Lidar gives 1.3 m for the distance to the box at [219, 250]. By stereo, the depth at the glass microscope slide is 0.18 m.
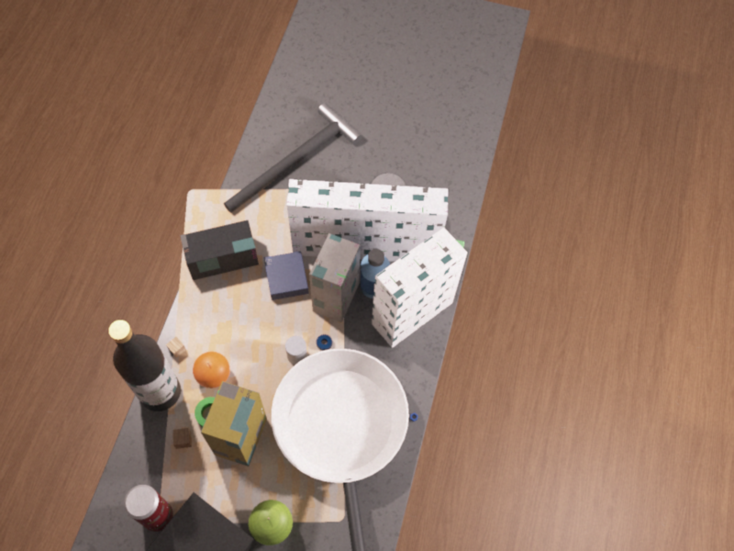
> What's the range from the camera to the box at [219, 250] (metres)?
1.3 m
